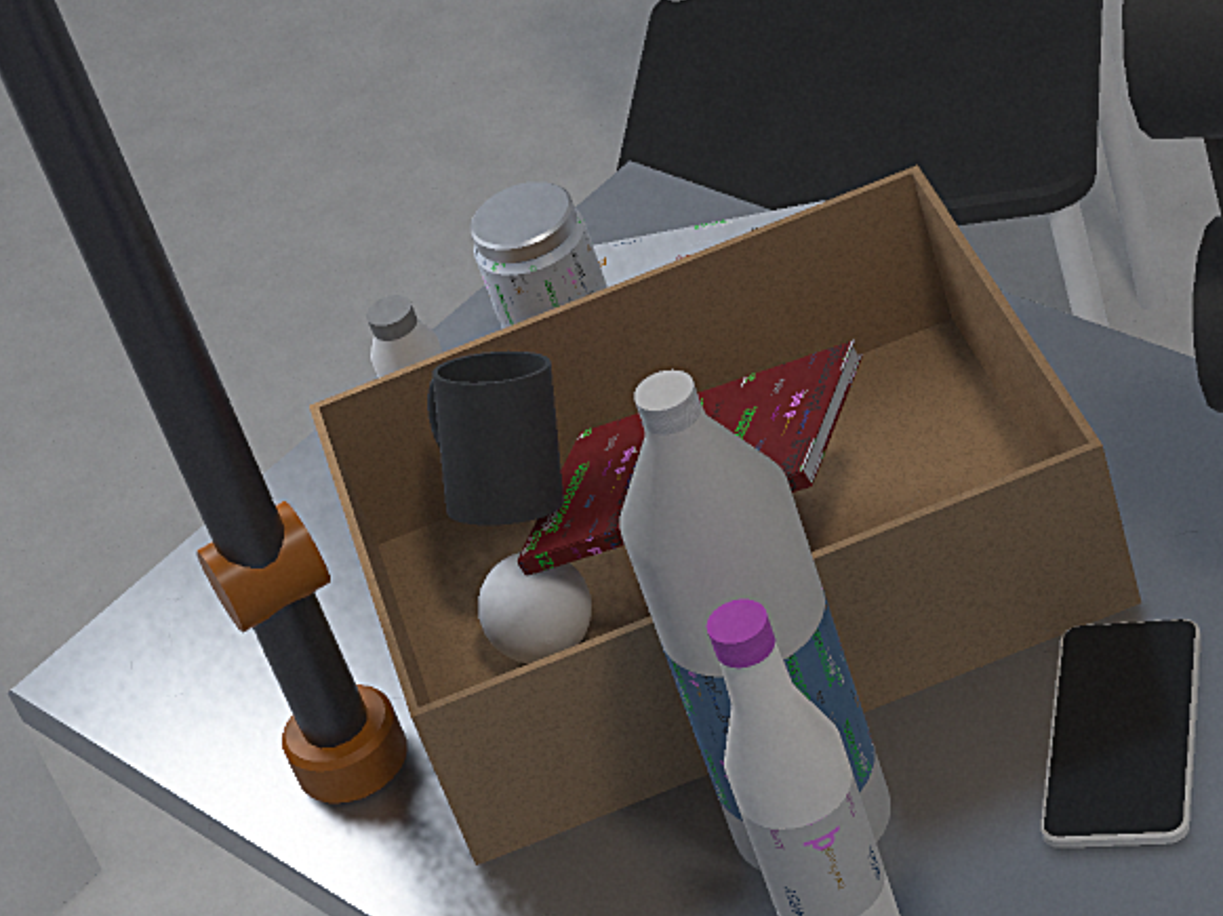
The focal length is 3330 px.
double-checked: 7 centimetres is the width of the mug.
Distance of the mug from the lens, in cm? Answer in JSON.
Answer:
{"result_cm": 193}
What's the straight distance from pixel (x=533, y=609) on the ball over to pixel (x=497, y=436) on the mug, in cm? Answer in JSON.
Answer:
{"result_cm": 10}
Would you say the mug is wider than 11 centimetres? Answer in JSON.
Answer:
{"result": false}
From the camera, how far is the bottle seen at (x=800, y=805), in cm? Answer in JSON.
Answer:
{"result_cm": 166}
